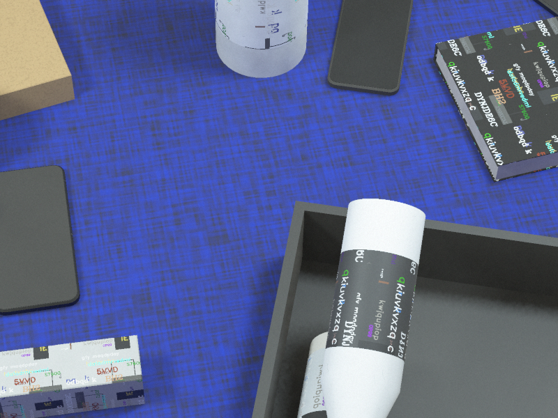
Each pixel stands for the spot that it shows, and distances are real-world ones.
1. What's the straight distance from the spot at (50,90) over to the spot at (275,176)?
~23 centimeters
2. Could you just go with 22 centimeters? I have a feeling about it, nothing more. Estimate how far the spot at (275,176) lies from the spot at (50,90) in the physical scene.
~23 centimeters
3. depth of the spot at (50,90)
~139 centimeters
